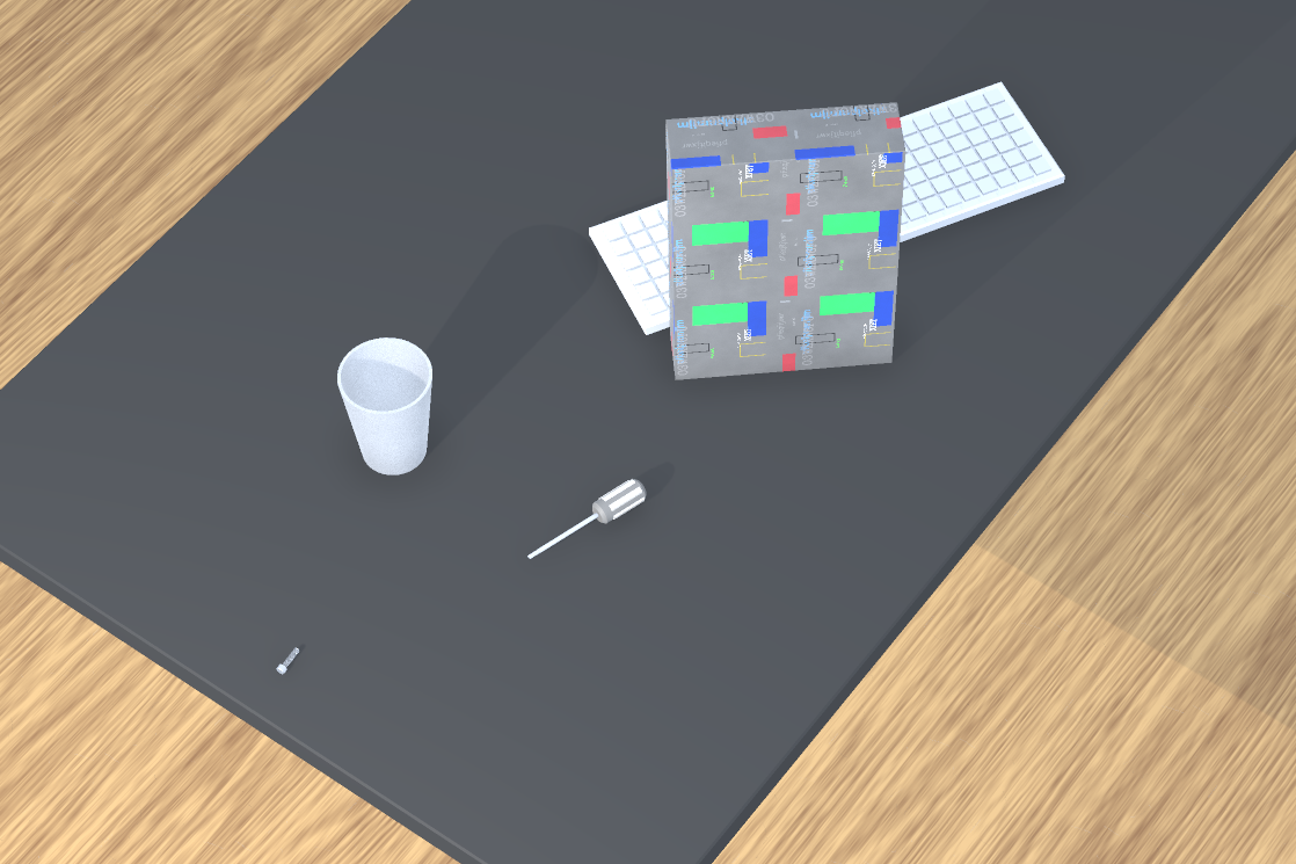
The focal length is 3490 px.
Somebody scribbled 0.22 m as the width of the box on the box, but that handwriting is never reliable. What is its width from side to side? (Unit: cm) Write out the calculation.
Distance ≈ 302.5 cm
Endpoints: (668, 249), (899, 232)
Apparent span = √((899 - 668)² + (249 - 232)²) = 232 px
Actual span = distance · apparent span / focal length = 302.5 · 232 / 3490 = 20.1 cm
